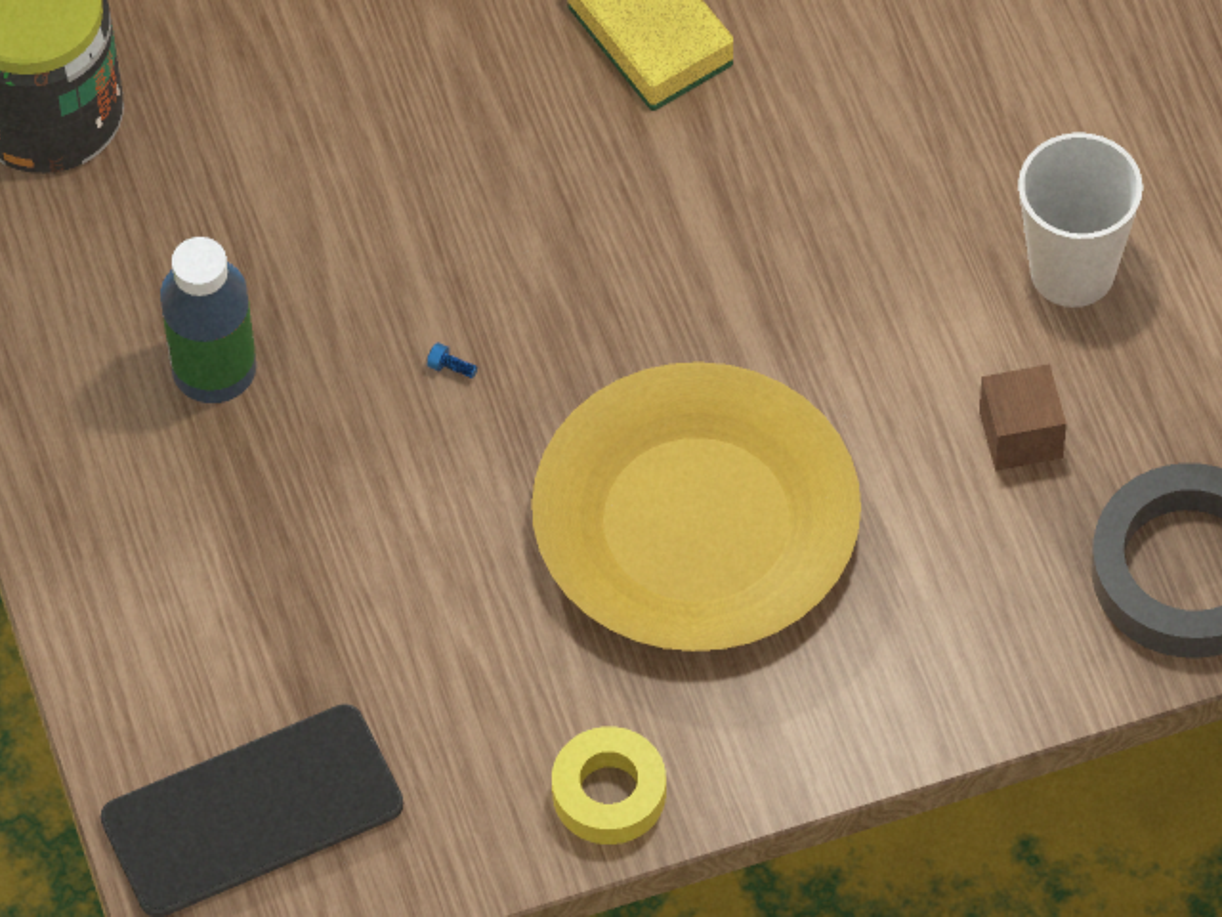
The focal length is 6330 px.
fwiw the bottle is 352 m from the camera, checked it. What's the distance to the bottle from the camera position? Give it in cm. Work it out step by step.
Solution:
352 m can't be right, so I'll go by the picture.
True size ≈ 4.8 cm
Edges: (164, 326), (249, 314)
Size in the image = √((249 − 164)² + (326 − 314)²) = 86 px
Depth = focal length × true size / size in the image = 6330 × 4.8 / 86 = 353.3 cm
